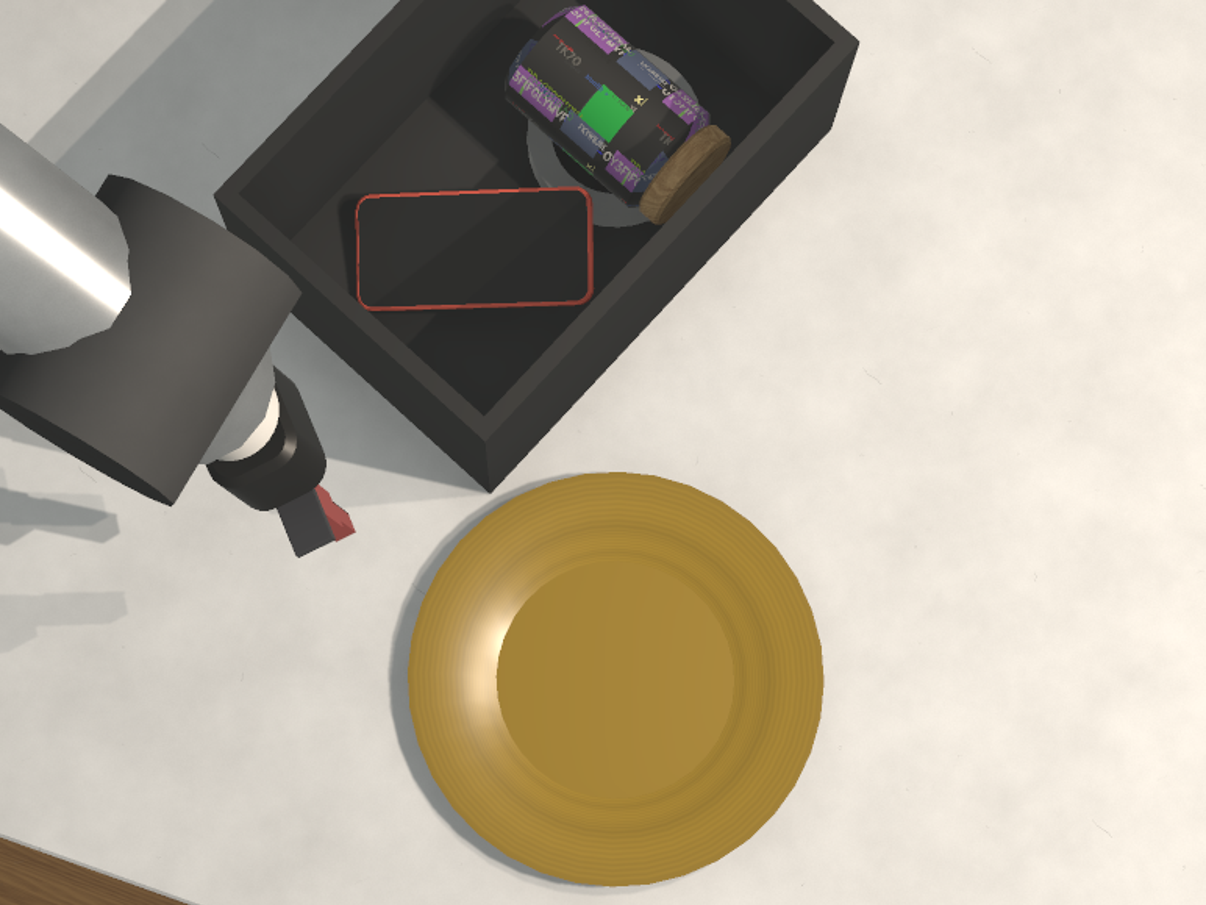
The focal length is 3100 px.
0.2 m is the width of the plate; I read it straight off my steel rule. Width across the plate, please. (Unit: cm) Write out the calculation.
Real size ≈ 20.0 cm, as given
No estimate is needed, so the answer is 20.0 cm.
